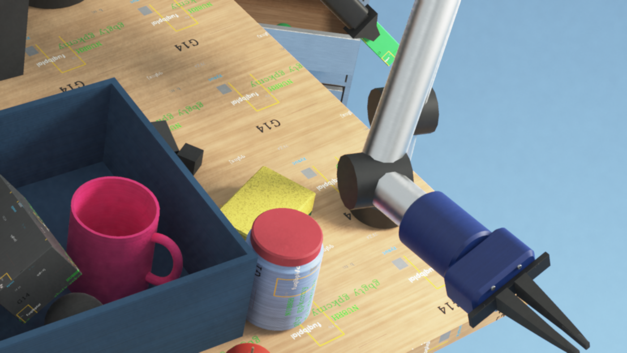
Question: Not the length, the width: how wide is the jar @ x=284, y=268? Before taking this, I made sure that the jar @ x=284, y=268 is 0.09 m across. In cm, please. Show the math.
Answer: Actual size ≈ 9.0 cm (from the question)
No estimate is needed, so the answer is 9.0 cm.
